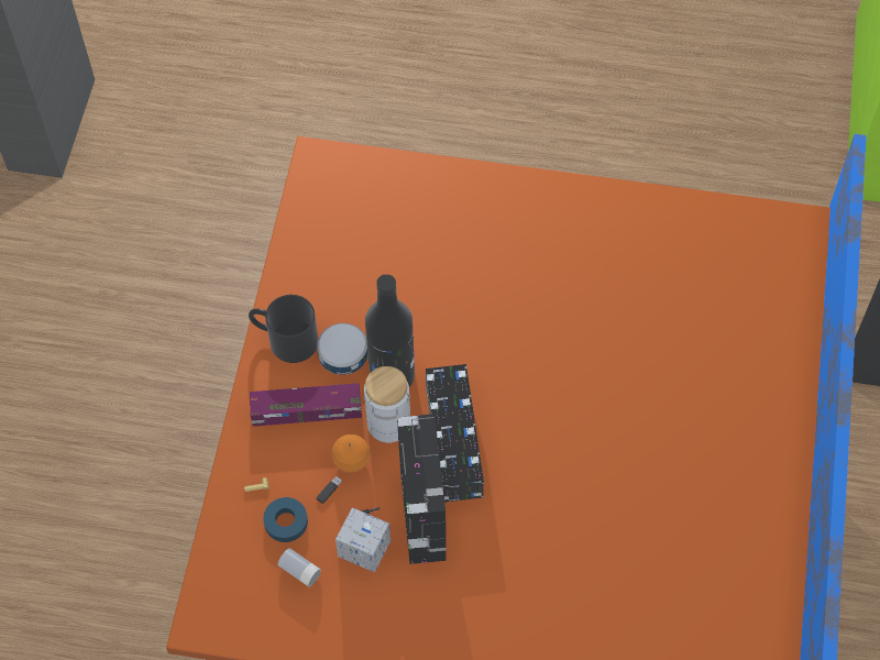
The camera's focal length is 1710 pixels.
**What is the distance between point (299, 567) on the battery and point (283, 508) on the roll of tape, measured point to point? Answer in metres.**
0.11 m

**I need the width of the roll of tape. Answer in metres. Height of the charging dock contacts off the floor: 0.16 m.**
0.07 m

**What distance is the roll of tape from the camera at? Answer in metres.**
2.75 m

